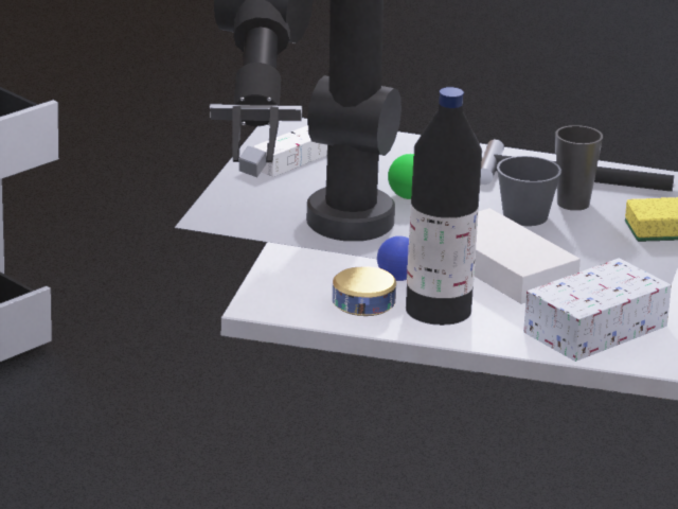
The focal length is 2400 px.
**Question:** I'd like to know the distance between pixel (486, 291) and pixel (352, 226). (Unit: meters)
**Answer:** 0.23 meters.

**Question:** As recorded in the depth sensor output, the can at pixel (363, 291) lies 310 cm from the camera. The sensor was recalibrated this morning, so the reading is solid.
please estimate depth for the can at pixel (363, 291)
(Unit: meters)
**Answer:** 3.1 meters.

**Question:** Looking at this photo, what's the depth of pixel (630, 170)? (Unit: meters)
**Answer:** 3.5 meters.

